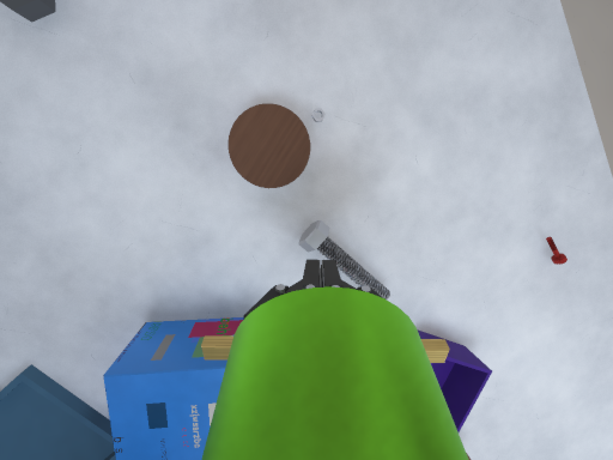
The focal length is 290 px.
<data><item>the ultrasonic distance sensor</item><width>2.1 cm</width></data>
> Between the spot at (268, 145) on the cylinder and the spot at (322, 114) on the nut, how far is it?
5.7 cm
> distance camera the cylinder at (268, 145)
22.2 cm
